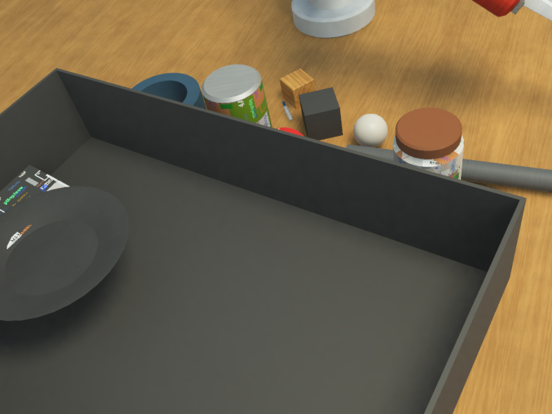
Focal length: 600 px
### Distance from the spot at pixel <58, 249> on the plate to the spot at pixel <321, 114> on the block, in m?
0.352

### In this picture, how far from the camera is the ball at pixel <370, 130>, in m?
0.733

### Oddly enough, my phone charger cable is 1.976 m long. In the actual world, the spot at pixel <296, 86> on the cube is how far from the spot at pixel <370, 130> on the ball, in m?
0.141

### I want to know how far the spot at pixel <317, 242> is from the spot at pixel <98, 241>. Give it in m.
0.239

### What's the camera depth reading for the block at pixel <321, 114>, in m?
0.759

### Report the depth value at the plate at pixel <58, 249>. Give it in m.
0.648

